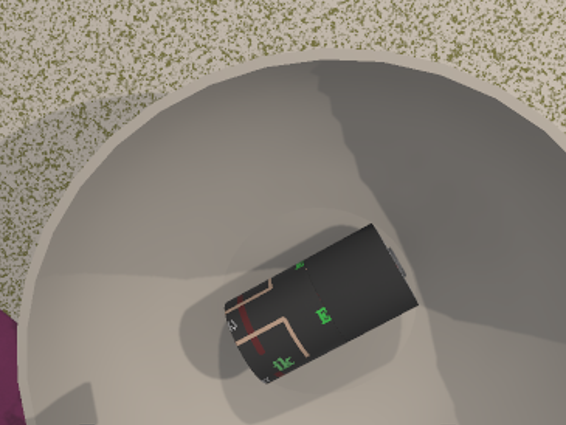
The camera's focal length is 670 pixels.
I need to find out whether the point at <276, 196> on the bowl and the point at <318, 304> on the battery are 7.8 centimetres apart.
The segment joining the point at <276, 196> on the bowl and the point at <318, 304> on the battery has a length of 4.6 centimetres.
